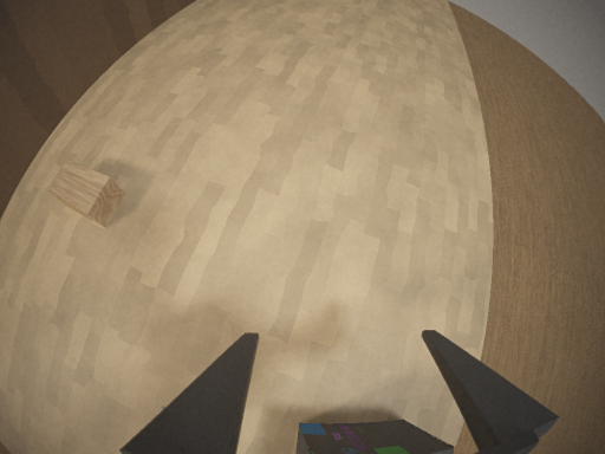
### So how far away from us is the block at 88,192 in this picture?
170 millimetres

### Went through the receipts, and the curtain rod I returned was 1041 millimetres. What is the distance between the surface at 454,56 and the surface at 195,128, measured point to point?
464 millimetres

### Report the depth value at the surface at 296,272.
201 millimetres

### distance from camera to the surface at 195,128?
240 millimetres

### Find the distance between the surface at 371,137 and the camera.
259 millimetres

